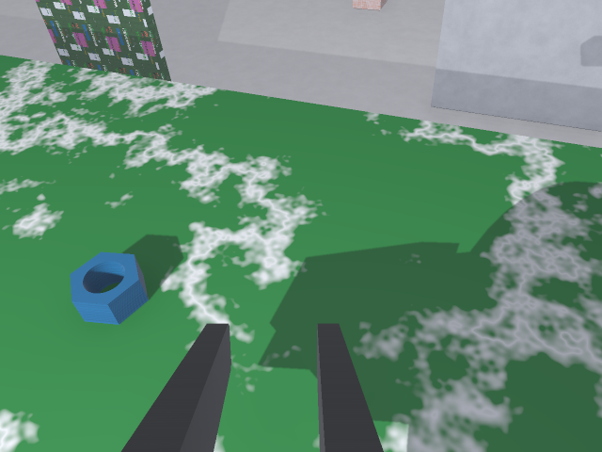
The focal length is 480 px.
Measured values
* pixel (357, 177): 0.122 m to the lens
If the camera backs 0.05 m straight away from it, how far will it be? 0.172 m.
